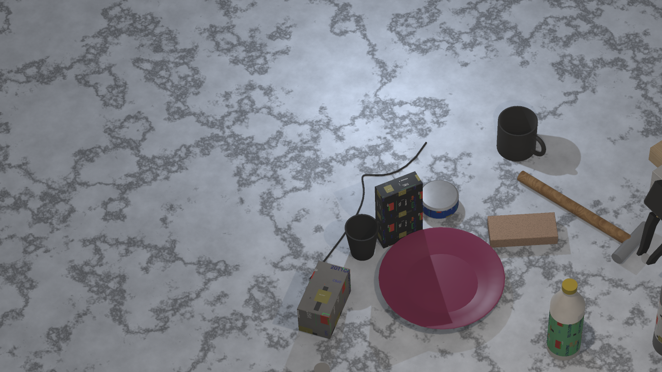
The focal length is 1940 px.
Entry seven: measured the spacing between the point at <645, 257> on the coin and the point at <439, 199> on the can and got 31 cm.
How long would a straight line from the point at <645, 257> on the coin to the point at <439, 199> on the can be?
31 cm

